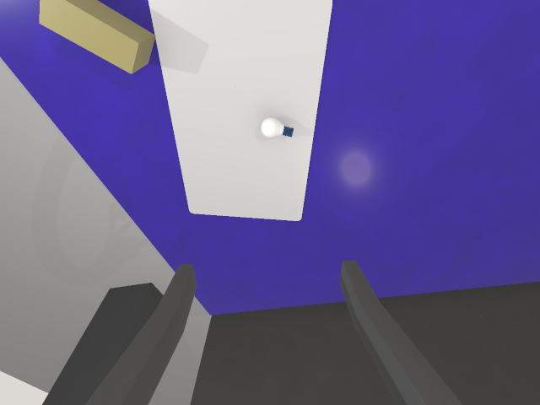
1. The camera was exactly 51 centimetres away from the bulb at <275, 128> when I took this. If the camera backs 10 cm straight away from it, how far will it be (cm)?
61 cm.
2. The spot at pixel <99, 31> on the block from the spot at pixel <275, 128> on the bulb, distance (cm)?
29.6 cm.
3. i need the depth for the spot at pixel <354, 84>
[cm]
48.9 cm.
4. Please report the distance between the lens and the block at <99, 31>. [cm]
40.3 cm.
